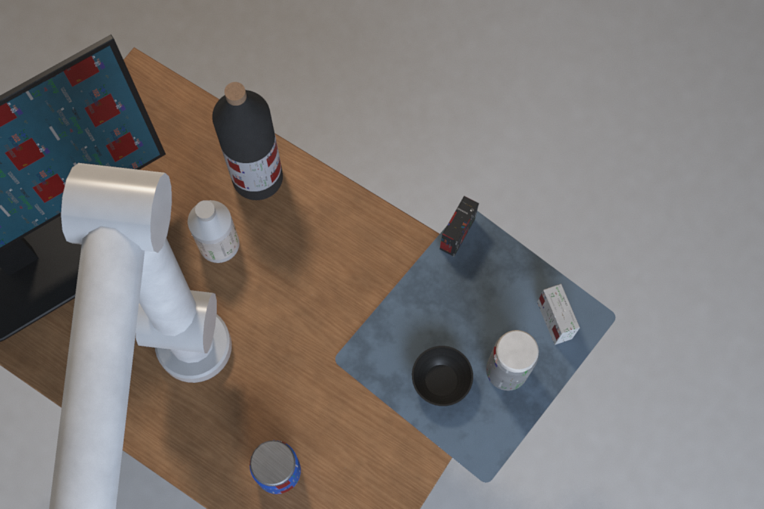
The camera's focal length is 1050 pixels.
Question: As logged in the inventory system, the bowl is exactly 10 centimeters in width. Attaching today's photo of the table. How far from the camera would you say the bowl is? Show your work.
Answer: Real size ≈ 10.0 cm (from the question)
Opposite edges: (412, 376), (473, 376)
Apparent size = 473 − 412 = 61 px
Distance = focal length × real size ÷ apparent size = 1050 × 10.0 ÷ 61 = 172.1 cm
